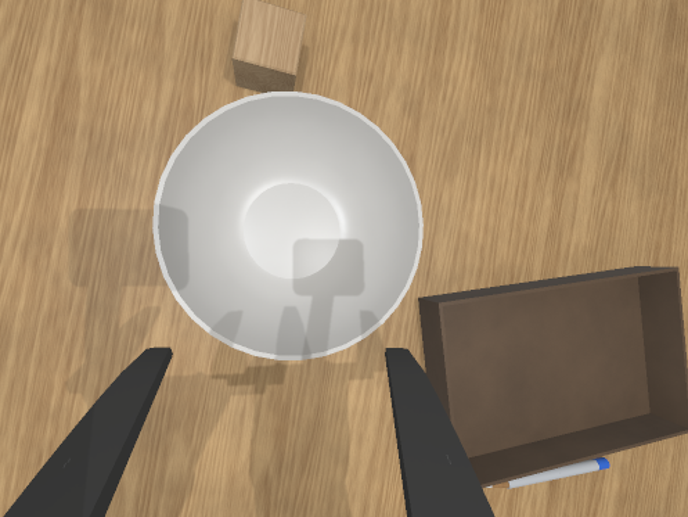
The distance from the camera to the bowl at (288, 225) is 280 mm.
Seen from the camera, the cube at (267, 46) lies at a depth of 240 mm.
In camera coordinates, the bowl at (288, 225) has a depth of 280 mm.
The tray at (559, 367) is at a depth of 331 mm.
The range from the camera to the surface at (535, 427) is 326 mm.
